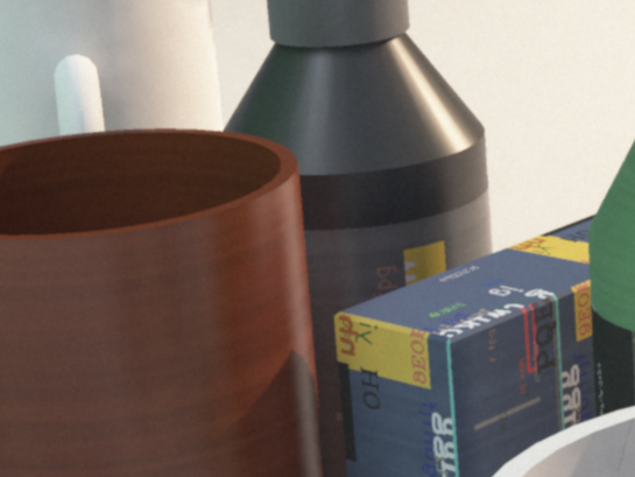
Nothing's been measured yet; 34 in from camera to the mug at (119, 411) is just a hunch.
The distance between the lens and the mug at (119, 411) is 16.9 in.
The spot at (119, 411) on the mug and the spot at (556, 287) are 3.4 in apart.
